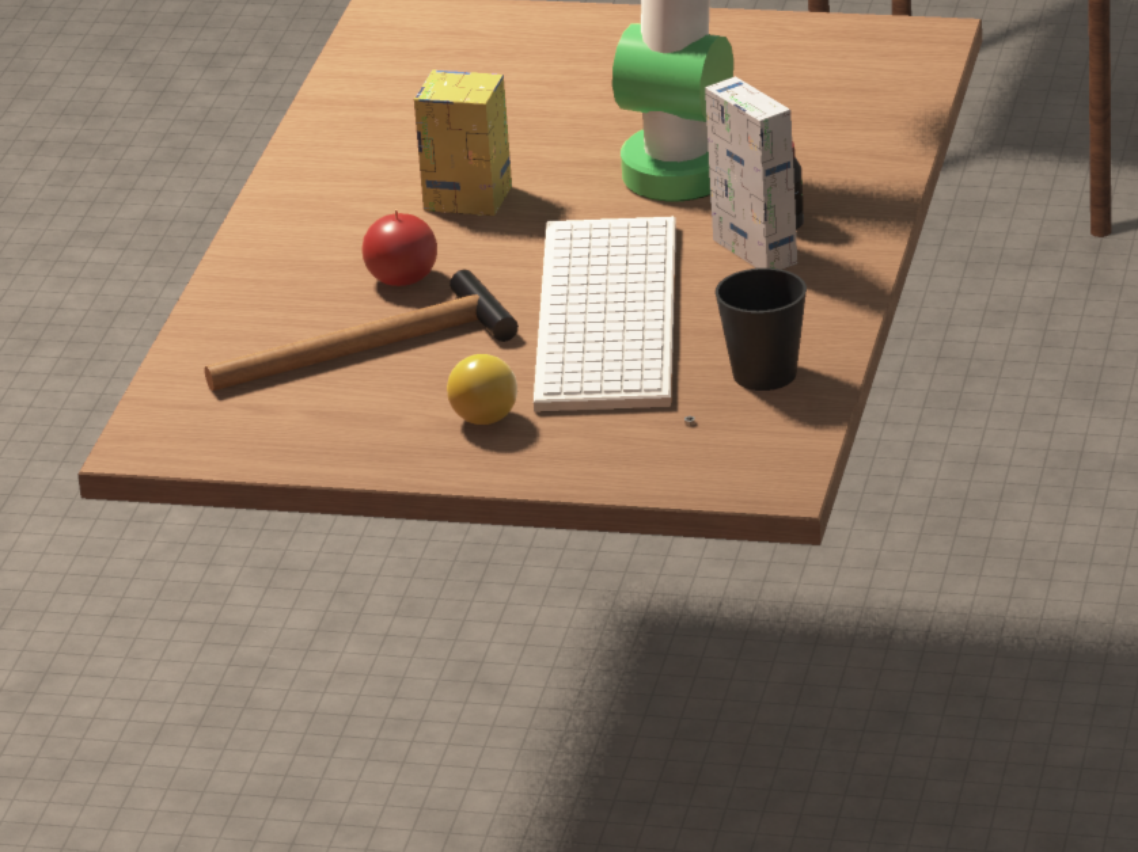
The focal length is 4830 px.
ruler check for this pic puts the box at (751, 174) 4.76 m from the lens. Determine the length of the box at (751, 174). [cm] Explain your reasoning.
Distance from the camera ≈ 476.0 cm (from the question)
Endpoints: (747, 85), (757, 268)
Apparent size = √((757 - 747)² + (268 - 85)²) = 183 px
True size = distance from the camera × apparent size / focal length = 476.0 × 183 / 4830 = 18.0 cm
